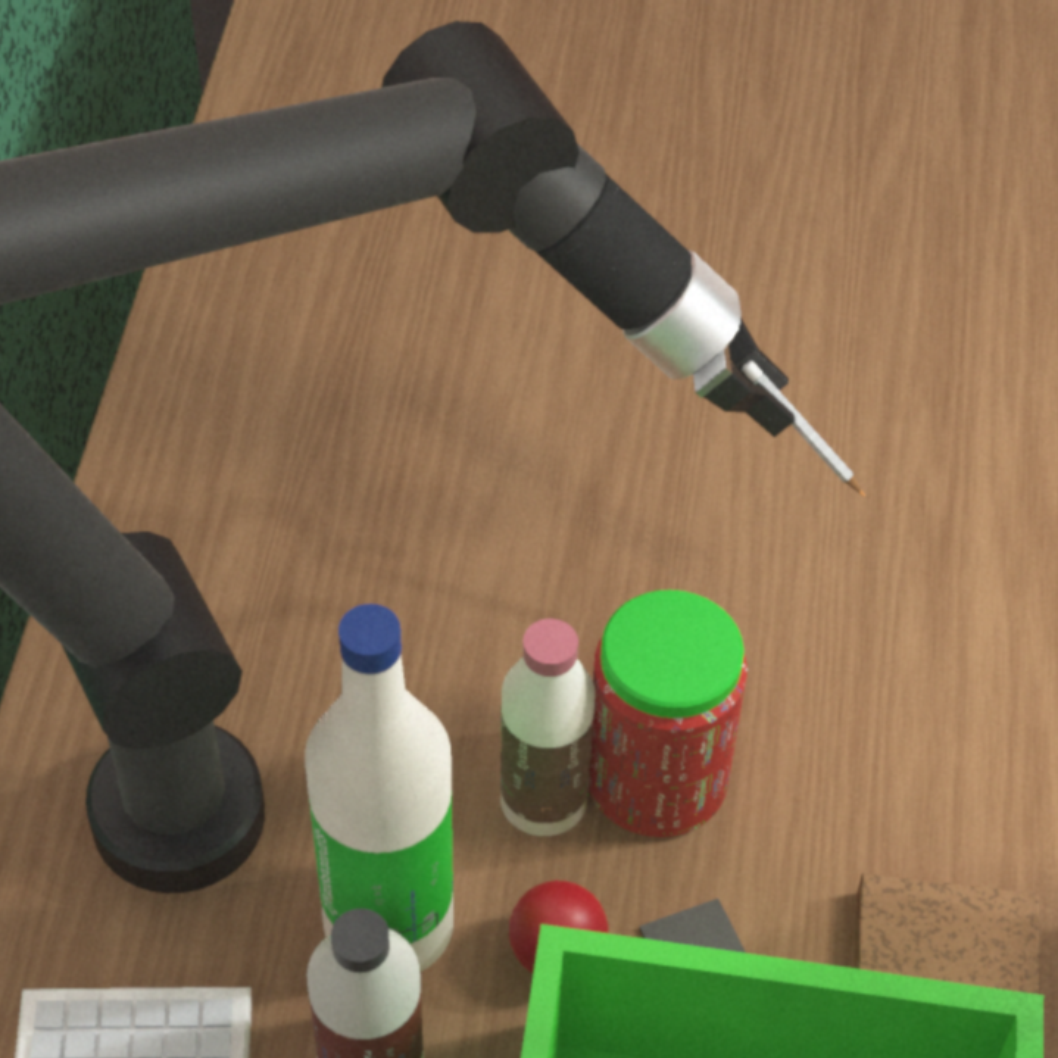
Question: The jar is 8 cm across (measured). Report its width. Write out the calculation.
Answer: Physical size ≈ 8.0 cm (as stated)
So the width is 8.0 cm.
